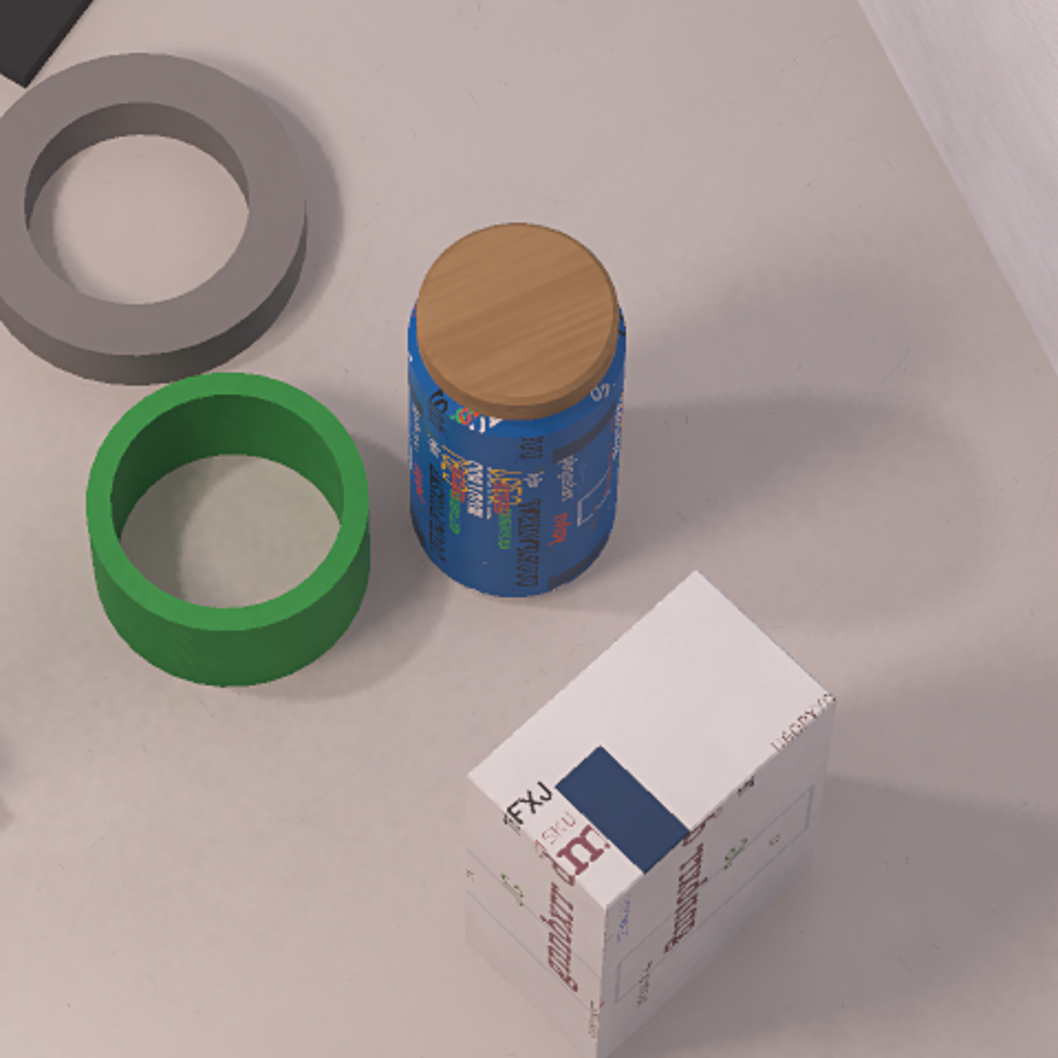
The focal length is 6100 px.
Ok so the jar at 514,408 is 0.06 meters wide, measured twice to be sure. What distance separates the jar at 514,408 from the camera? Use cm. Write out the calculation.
Physical size = 6.0 cm (as stated)
Endpoints: (408, 409), (620, 409)
Apparent size = 620 − 408 = 212 px
Depth = focal length × physical size / apparent size = 6100 × 6.0 / 212 = 172.6 cm
